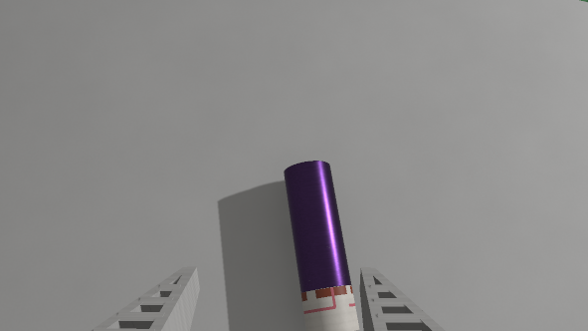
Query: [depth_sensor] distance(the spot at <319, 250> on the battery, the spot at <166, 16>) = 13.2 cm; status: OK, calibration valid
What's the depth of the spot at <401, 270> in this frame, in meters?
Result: 0.18
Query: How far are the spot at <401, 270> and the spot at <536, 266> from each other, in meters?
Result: 0.056
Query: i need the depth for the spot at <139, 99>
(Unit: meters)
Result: 0.198
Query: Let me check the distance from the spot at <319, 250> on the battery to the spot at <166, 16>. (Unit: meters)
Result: 0.132
